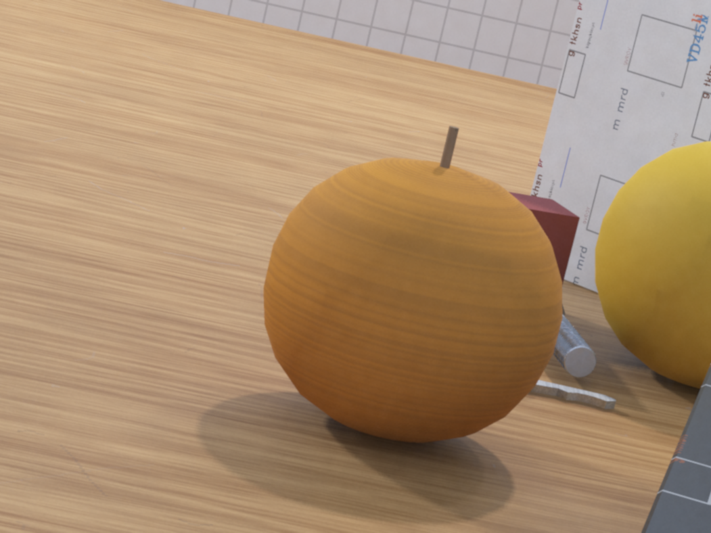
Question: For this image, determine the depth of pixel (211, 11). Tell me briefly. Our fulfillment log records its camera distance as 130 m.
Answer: 130 m can't be right. It looks like about 133.3 cm.

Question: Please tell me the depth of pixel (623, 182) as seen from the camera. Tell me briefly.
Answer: That's 76 cm.

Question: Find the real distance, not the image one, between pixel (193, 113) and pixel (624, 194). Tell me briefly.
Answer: roughly 33.2 cm

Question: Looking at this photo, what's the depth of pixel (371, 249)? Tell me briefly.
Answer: About 50.6 cm from the camera.

